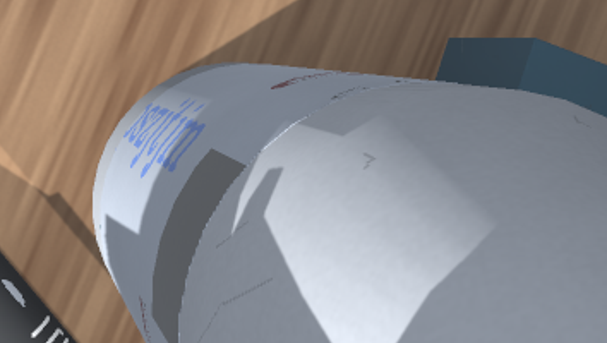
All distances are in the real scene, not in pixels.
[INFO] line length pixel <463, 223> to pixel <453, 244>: 0.2 cm.
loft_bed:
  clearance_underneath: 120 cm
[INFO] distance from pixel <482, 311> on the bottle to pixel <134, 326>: 14.3 cm.
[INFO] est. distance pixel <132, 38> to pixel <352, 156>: 11.8 cm.
